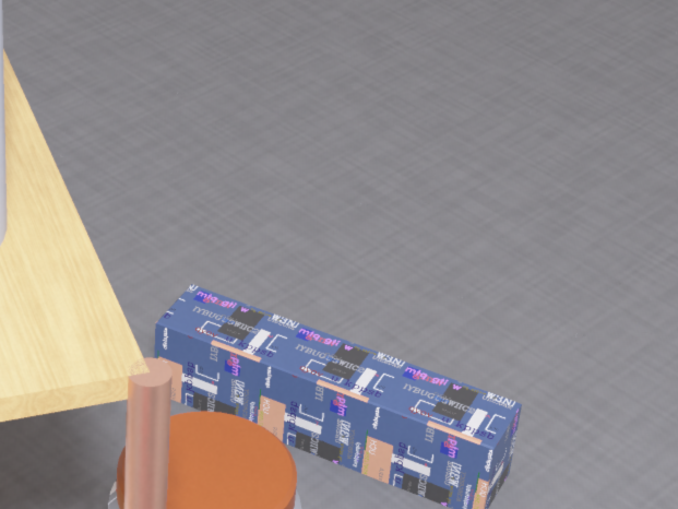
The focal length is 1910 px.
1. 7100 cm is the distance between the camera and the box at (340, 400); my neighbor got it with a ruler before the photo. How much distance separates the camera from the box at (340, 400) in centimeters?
That 7100 cm doesn't fit this picture. I'd estimate 89.3 cm.
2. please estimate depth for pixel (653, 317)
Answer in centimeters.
103.1 cm
